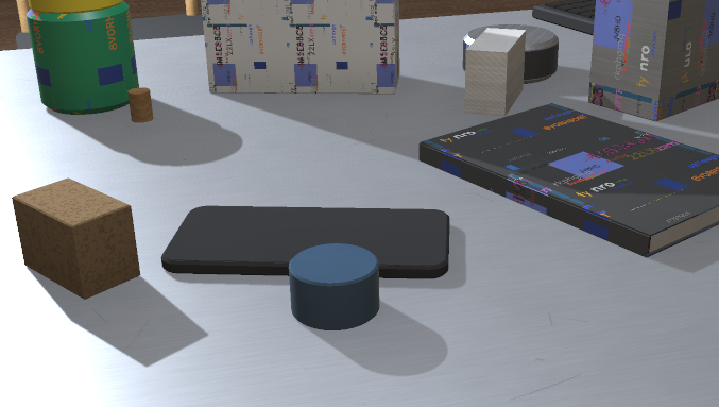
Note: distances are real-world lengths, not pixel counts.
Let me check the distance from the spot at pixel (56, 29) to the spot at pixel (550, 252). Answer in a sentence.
It's about 0.442 m.
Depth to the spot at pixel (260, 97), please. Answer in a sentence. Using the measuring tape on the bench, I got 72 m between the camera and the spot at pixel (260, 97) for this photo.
That 72 m doesn't fit this picture. I'd estimate 0.822 m.
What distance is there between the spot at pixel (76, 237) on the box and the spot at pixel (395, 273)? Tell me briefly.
Close to 0.167 m.
